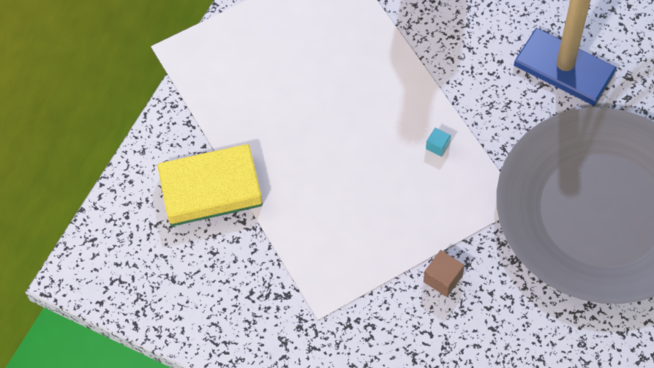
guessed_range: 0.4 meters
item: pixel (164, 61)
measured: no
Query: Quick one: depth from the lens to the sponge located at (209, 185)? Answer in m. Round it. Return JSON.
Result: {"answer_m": 1.5}
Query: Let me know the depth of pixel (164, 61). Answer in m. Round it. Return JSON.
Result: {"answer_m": 1.6}
